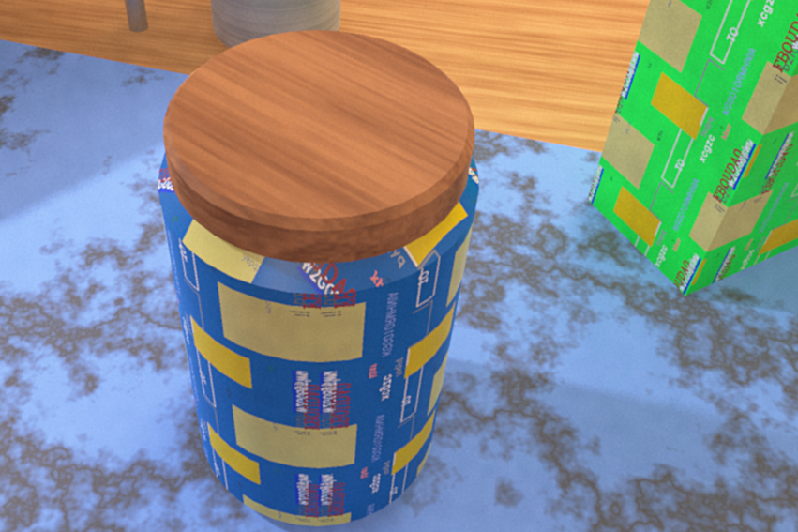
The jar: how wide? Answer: approximately 77 mm
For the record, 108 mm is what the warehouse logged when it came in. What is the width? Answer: 108 mm
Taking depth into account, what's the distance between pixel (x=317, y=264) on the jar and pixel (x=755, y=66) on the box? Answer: approximately 267 mm
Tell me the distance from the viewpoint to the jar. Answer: approximately 289 mm
